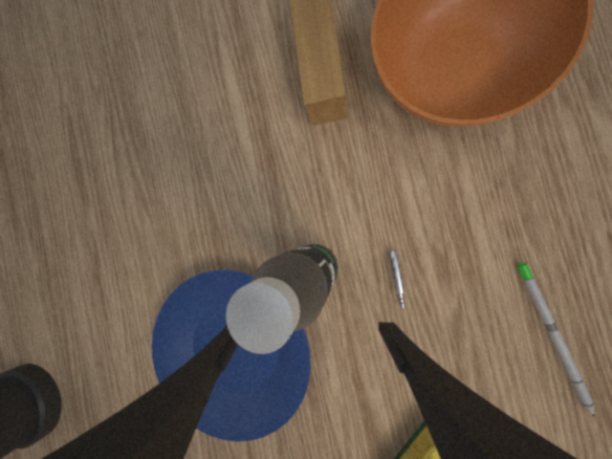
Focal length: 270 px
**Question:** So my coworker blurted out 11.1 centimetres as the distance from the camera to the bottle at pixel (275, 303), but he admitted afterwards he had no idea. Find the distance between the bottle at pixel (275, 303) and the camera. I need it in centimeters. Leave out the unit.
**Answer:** 11.2

